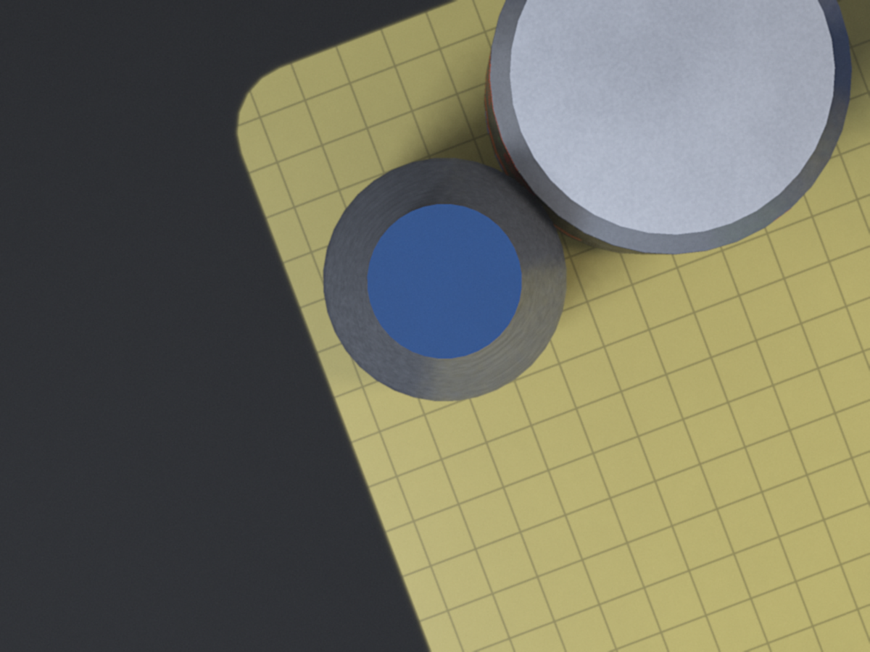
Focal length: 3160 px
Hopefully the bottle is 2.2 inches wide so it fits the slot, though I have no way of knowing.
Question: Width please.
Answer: 2 inches

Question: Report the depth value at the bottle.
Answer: 24.1 inches

